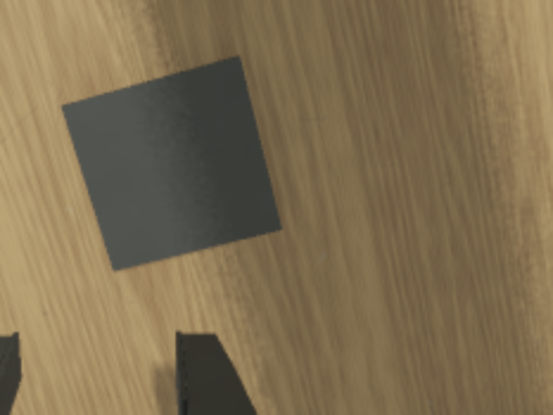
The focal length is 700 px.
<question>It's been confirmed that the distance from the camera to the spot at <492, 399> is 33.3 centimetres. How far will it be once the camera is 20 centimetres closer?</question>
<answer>13.3 centimetres</answer>
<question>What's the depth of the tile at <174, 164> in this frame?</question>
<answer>28.2 centimetres</answer>
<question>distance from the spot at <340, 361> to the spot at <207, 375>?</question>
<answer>19.1 centimetres</answer>
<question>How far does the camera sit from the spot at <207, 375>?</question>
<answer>13.6 centimetres</answer>
